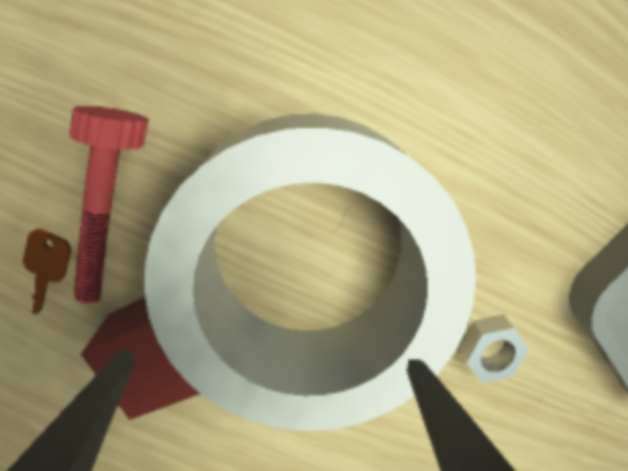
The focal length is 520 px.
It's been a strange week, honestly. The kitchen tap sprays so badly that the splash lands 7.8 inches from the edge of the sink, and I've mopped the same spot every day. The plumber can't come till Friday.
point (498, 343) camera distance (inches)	8.9
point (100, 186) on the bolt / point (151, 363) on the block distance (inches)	2.7
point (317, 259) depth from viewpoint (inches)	8.3
